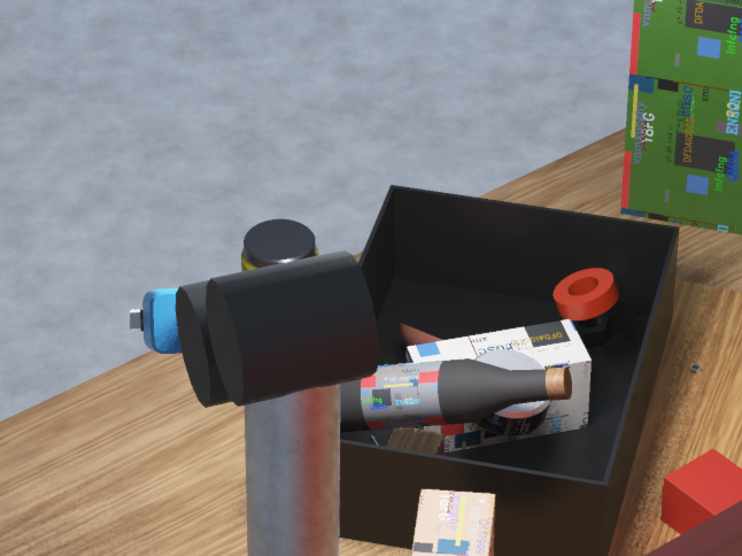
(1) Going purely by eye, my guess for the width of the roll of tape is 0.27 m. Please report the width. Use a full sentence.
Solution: The true width of the roll of tape is 0.06 m.
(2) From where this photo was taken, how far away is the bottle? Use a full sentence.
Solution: The distance between the lens and the bottle is 2.66 m.
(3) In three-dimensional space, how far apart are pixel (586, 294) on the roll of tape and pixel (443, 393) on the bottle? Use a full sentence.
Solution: Taking depth into account, pixel (586, 294) on the roll of tape and pixel (443, 393) on the bottle are 0.25 m apart.
